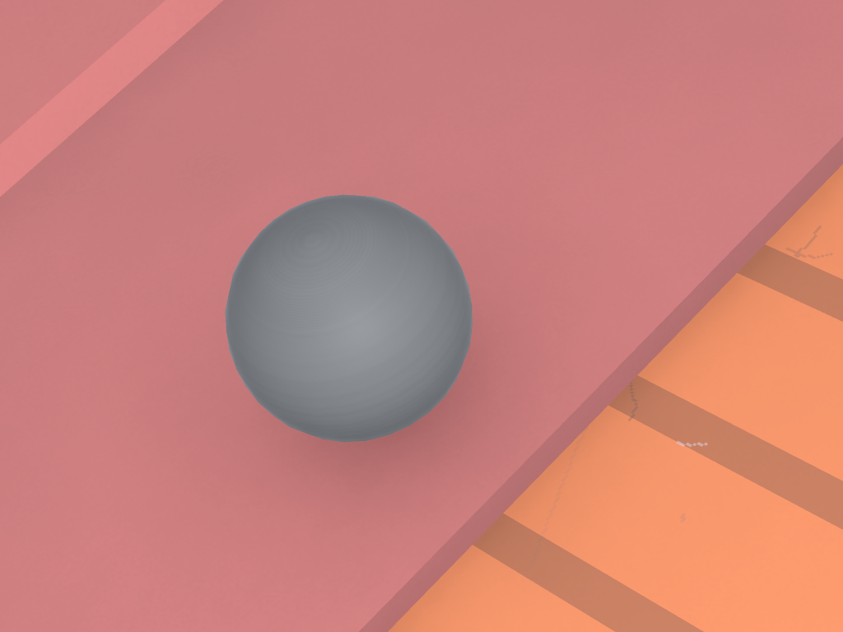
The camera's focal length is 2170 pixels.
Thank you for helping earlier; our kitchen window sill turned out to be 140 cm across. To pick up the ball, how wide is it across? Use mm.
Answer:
roughly 43 mm
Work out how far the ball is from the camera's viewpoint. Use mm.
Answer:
roughly 364 mm
